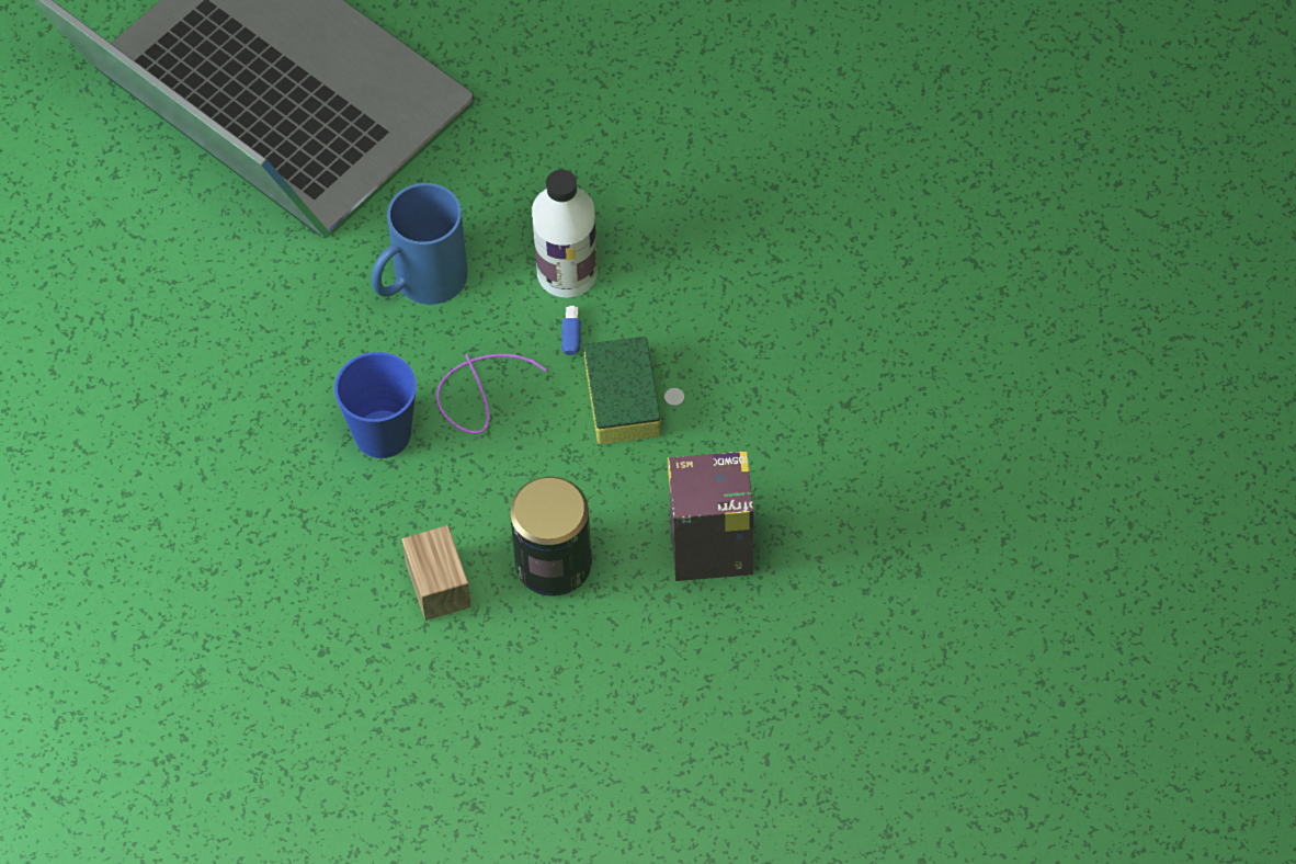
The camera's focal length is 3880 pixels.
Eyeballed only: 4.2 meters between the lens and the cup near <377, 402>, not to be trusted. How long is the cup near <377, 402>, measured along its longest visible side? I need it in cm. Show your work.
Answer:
Depth ~ 378.5 cm
Endpoints: (375, 352), (375, 457)
Size in pixels = 457 - 352 = 105 px
Actual size = depth * size in pixels / focal length = 378.5 * 105 / 3880 = 10.2 cm
